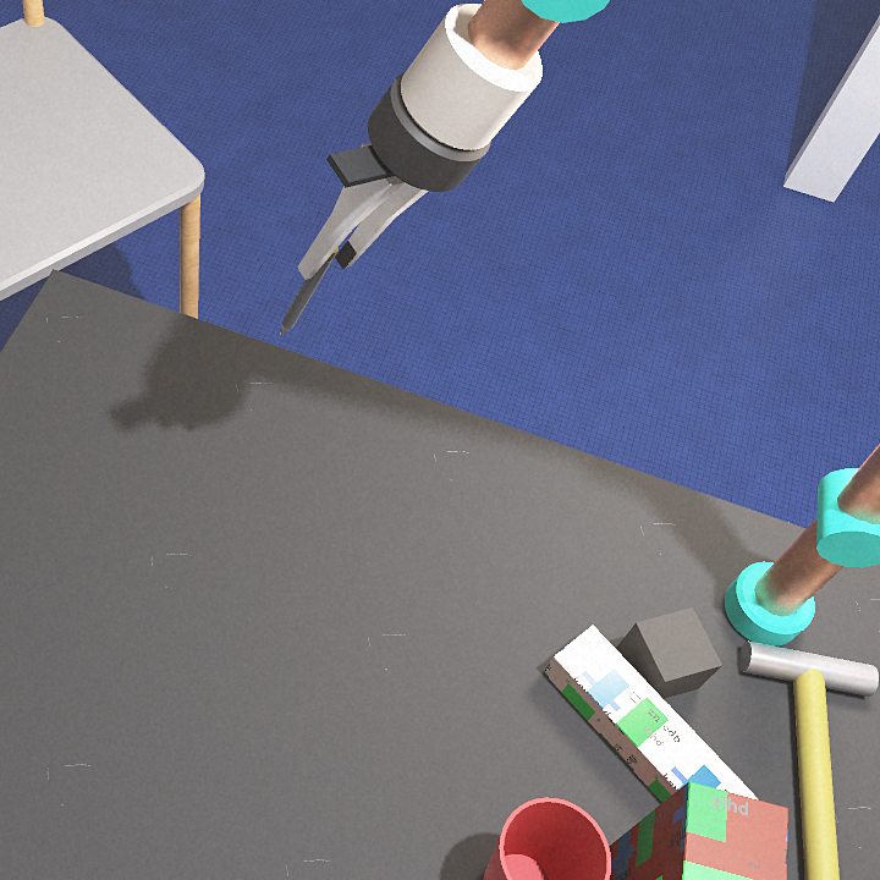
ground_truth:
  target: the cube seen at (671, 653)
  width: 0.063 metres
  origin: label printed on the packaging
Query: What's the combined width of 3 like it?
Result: 0.189 metres
